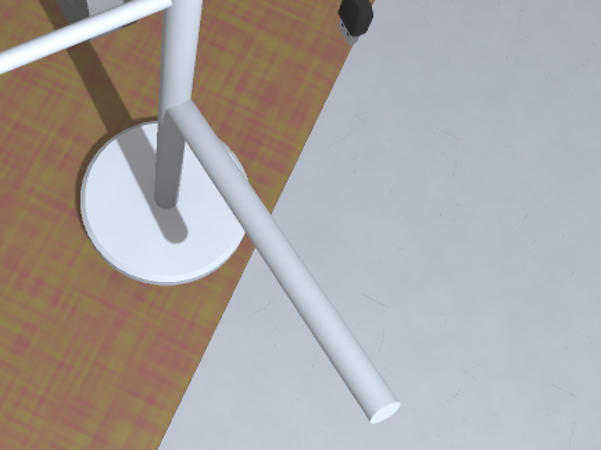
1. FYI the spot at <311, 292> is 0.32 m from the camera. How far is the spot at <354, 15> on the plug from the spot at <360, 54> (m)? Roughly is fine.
0.99 m
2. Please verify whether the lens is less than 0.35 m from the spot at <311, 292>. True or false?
True
